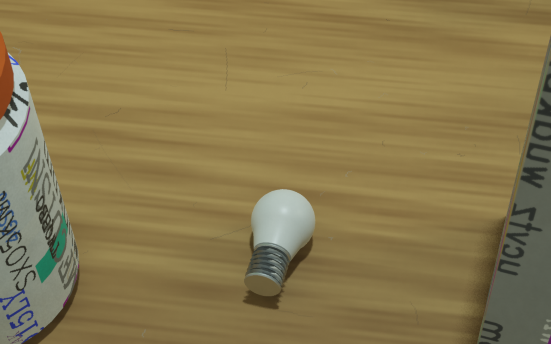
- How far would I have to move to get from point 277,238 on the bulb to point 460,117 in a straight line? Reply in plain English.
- Roughly 108 millimeters in a straight line.
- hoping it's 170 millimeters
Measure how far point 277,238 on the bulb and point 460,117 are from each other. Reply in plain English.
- Somewhere around 108 millimeters.
